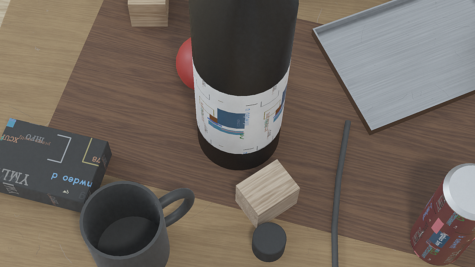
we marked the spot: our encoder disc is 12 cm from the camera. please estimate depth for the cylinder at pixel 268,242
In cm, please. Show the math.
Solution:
True size ≈ 3.2 cm
Edge pixels: (252, 238), (285, 245)
Apparent size = √((285 - 252)² + (245 - 238)²) = 34 px
Focal length ≈ 740 px
Depth = focal length × true size / apparent size = 740 × 3.2 / 34 = 69.6 cm
